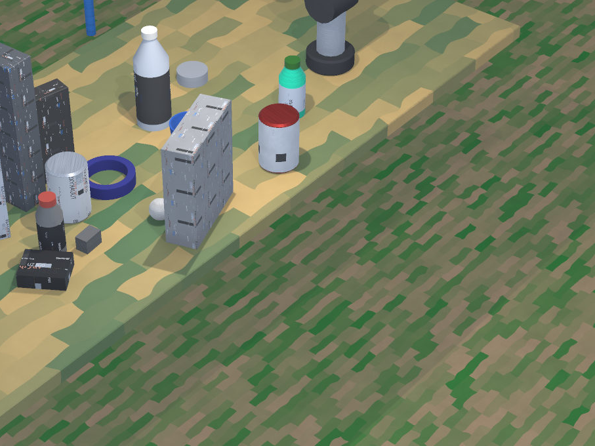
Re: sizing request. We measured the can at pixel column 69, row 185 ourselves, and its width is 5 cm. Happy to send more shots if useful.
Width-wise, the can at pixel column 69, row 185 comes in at 5 cm.
